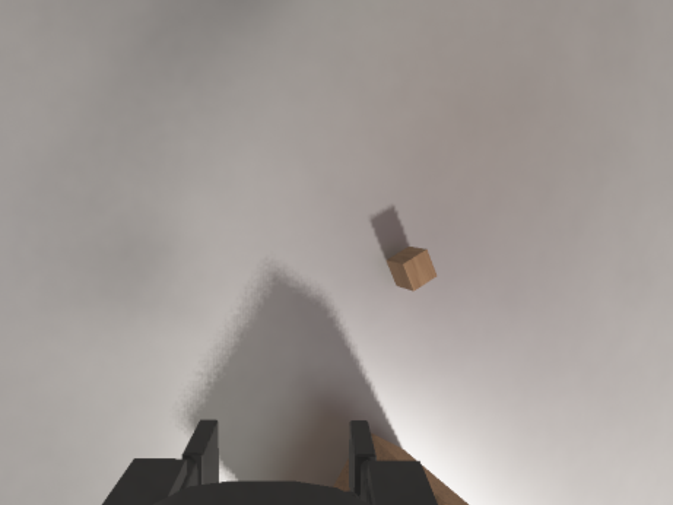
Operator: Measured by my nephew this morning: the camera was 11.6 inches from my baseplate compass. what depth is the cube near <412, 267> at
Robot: ~13.1 inches
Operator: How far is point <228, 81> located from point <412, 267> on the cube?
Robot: ~6.7 inches
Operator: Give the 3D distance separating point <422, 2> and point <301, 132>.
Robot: ~5.2 inches
